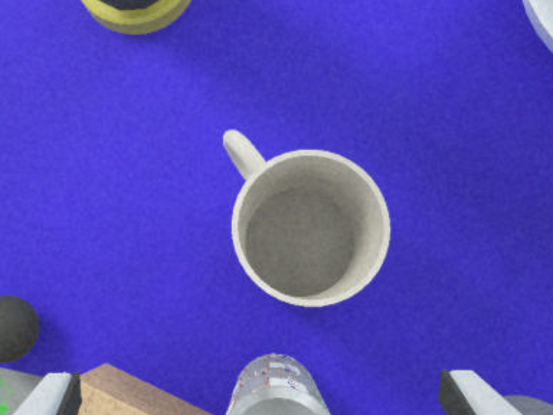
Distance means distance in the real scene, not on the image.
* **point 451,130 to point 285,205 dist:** 12.7cm
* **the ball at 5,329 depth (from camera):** 34.4cm
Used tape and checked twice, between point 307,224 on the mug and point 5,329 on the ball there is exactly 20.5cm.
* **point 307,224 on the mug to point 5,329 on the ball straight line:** 20.5cm
